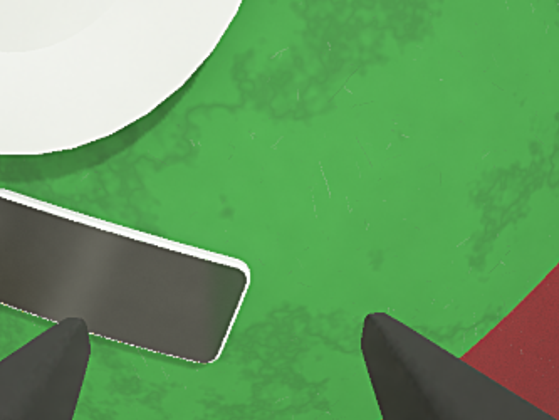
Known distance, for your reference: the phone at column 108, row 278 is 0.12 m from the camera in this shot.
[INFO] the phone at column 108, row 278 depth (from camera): 0.12 m
